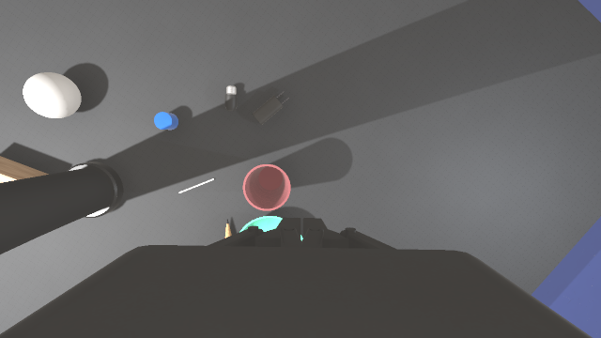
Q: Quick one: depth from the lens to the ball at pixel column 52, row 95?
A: 420 millimetres
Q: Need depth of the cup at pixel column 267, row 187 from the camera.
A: 504 millimetres
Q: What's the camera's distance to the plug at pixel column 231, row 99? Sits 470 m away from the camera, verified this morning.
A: I think there's been a mix-up: it looks like 470 millimetres, not 470 m.
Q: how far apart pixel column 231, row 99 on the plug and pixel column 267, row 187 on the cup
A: 154 millimetres
